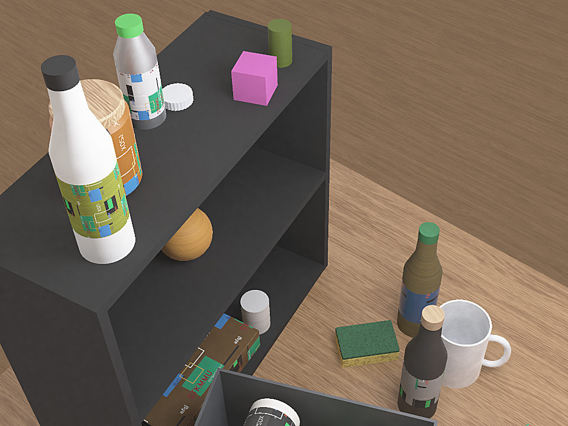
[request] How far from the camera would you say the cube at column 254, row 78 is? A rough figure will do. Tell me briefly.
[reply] Its depth is about 99 cm.
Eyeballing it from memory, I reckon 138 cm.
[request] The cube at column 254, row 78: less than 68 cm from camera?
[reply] no
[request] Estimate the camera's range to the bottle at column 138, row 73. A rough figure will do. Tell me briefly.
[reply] Somewhere near 93 cm.
